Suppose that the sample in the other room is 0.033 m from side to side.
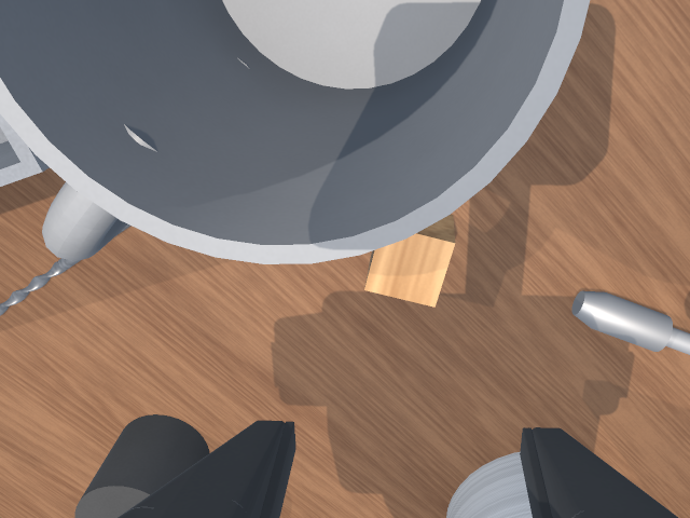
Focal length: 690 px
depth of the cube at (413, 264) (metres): 0.19
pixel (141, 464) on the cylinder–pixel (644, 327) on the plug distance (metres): 0.17
